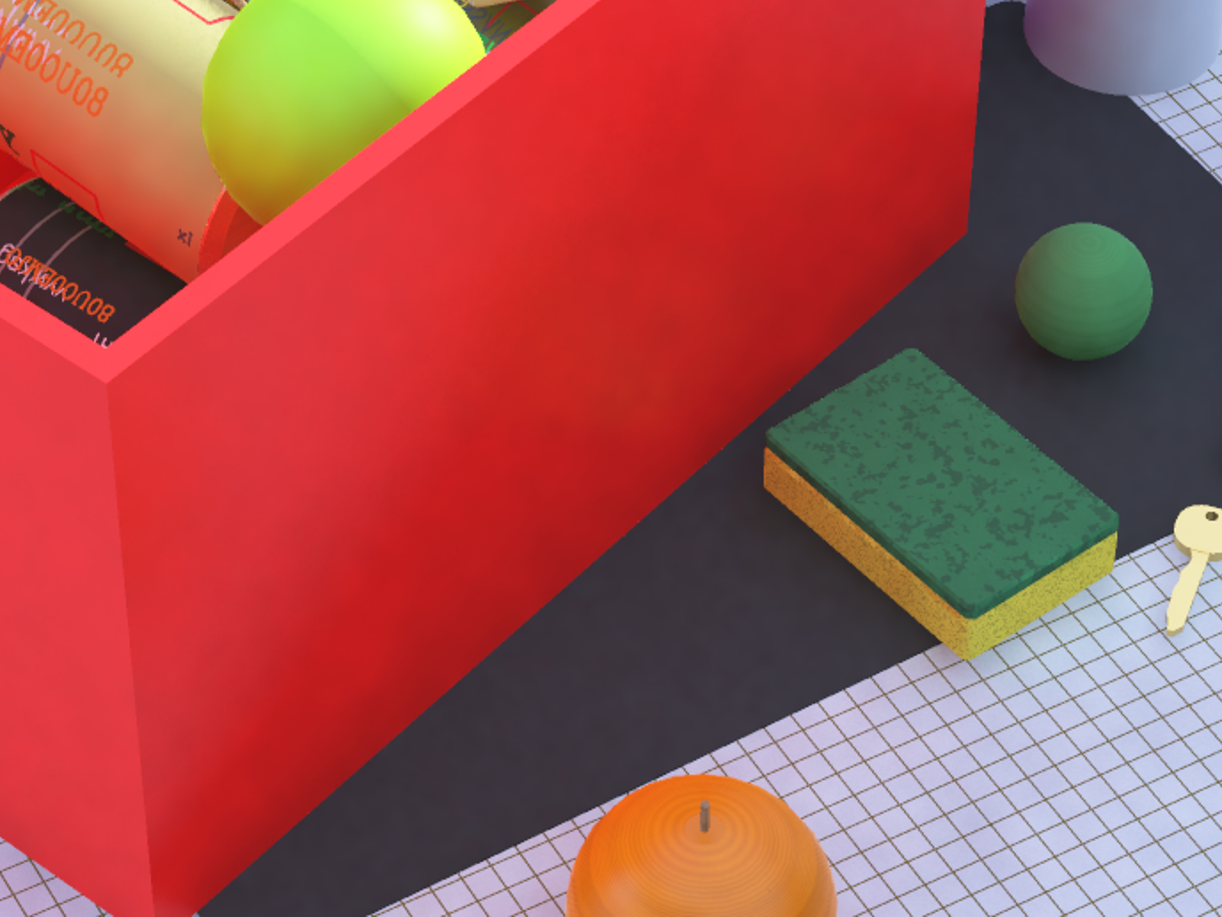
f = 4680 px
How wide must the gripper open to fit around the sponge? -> Edge to edge, the sponge spans 0.2 ft.
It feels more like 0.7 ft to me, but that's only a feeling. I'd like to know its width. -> The width across the sponge works out to 0.2 ft.
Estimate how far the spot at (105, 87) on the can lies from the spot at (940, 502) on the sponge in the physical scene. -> From the spot at (940, 502) on the sponge to the spot at (105, 87) on the can it is 0.9 ft.
